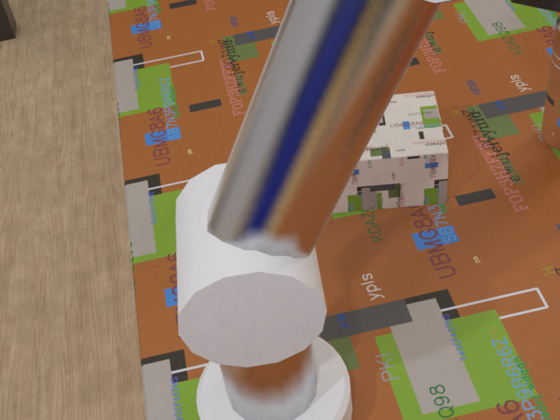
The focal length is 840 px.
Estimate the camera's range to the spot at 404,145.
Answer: Approx. 75.1 centimeters
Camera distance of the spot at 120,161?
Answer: Approx. 236.1 centimeters
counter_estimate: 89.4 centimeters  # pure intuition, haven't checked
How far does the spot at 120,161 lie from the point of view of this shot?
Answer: Approx. 236.1 centimeters
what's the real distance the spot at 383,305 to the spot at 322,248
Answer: Approx. 8.6 centimeters
